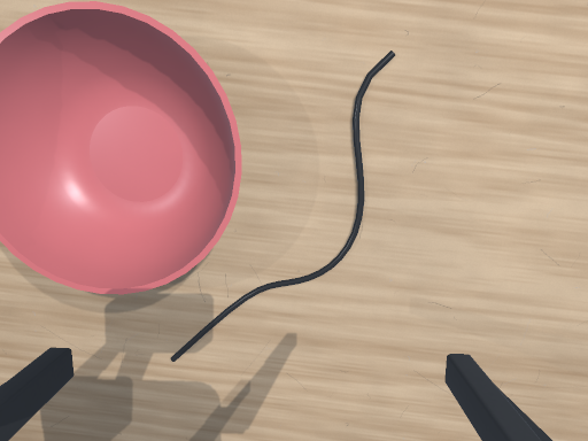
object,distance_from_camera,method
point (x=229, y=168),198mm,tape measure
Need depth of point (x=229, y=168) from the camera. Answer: 198mm
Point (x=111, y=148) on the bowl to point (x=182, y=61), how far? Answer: about 70mm
